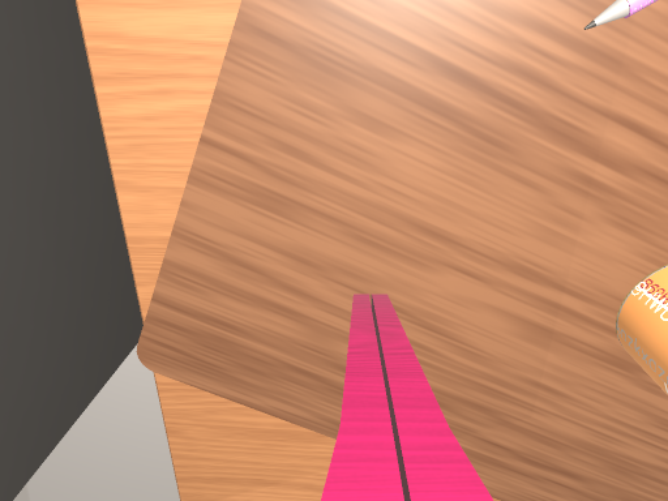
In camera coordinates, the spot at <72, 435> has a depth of 143.8cm.
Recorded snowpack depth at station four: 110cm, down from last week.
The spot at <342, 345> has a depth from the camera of 24.7cm.
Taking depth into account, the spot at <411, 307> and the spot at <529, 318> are 6.5cm apart.
